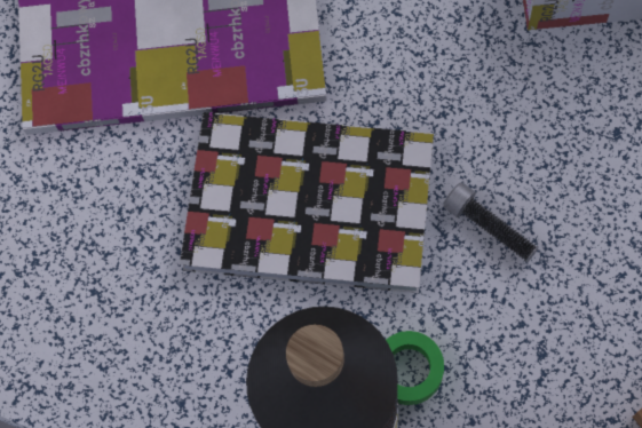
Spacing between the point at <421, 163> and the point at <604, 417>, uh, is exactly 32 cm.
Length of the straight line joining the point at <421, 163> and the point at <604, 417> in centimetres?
32
